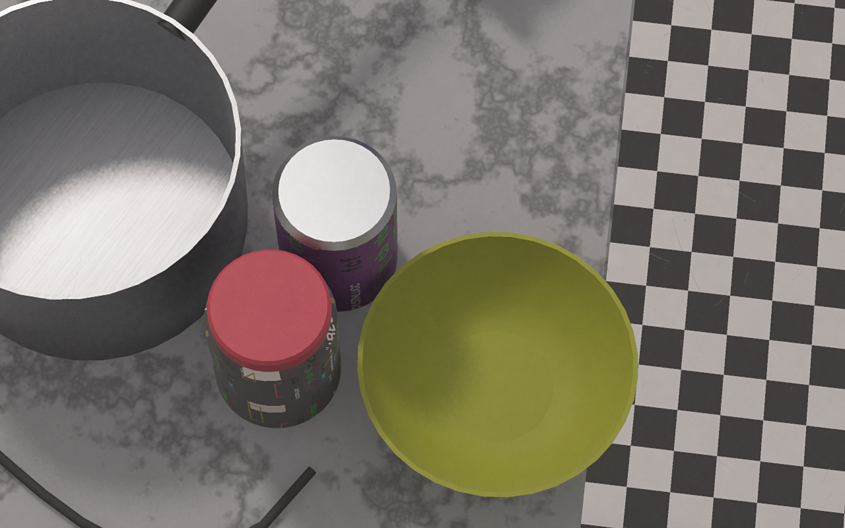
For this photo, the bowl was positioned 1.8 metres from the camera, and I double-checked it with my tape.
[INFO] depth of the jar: 1.66 metres
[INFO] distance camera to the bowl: 1.8 metres
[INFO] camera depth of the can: 1.7 metres
